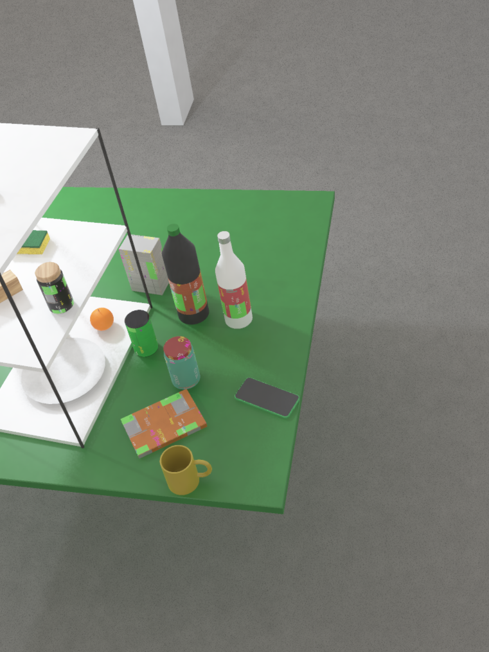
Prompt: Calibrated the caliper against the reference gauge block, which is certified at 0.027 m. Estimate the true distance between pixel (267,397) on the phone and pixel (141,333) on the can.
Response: 0.37 m

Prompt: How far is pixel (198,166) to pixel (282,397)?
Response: 2.13 m

